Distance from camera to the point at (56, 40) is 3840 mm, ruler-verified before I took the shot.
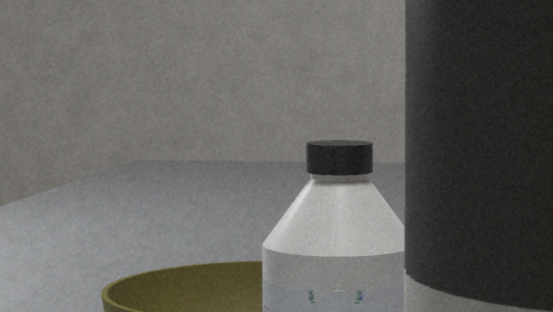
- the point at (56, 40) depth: 3840 mm
